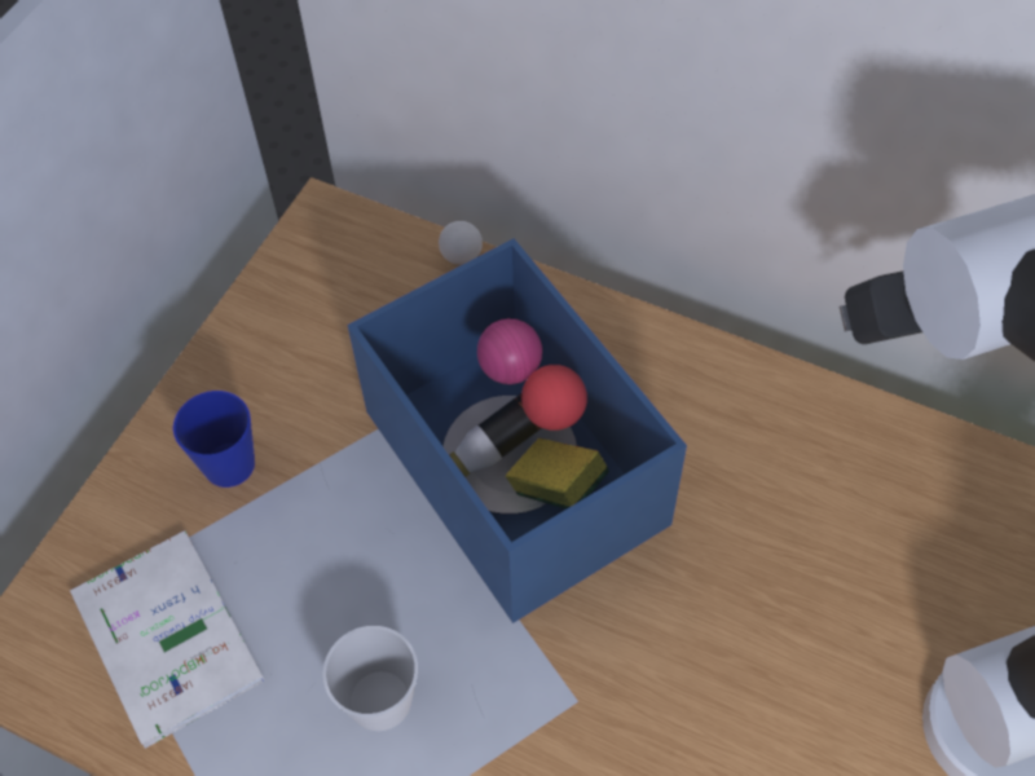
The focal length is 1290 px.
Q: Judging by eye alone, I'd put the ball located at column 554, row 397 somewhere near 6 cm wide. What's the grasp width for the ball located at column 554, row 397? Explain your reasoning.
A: Depth ≈ 130.3 cm
Edges: (531, 375), (576, 419)
Apparent size = √((576 − 531)² + (419 − 375)²) = 63 px
Physical size = depth × apparent size ÷ focal length = 130.3 × 63 ÷ 1290 = 6.4 cm
